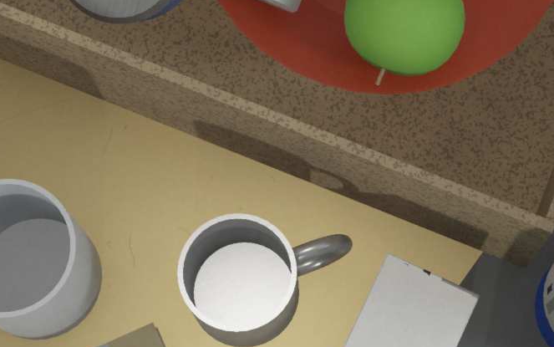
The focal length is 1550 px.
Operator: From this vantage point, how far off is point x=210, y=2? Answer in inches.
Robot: 39.8 inches or so.
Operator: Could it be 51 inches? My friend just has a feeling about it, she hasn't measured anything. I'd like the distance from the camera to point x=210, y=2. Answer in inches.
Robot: Around 39.8 inches.
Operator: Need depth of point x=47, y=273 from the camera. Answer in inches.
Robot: Approximately 38.3 inches.
